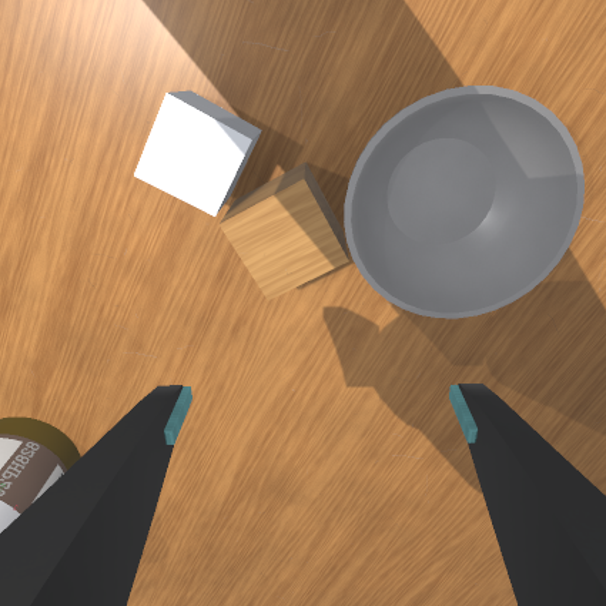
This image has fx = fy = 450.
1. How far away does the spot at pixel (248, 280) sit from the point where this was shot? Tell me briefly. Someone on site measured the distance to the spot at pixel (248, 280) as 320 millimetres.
320 millimetres, as you mentioned.
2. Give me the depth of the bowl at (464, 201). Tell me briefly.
284 millimetres.
